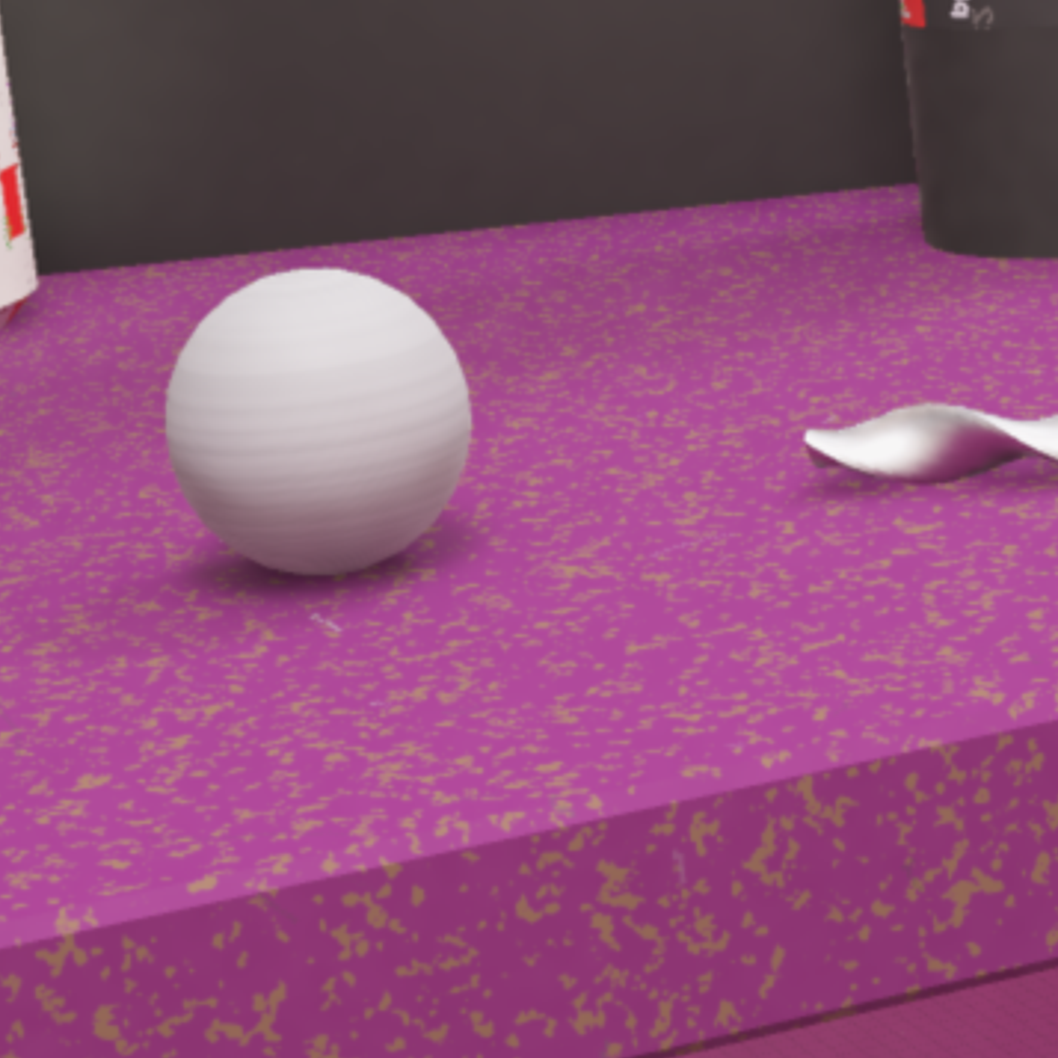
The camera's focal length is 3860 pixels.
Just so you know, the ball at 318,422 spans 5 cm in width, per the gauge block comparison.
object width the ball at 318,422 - 5 cm.
